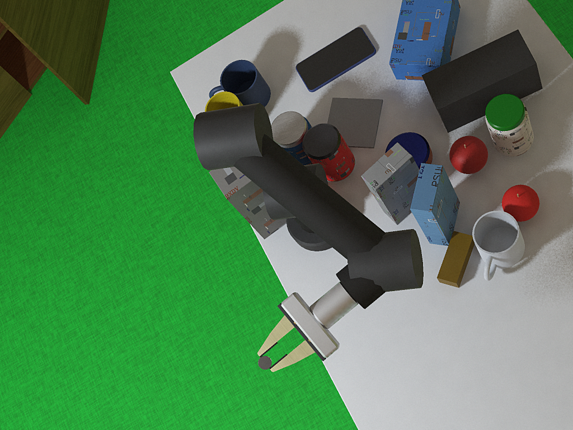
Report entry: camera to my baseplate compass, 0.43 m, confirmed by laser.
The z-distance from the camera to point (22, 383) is 3.16 m.
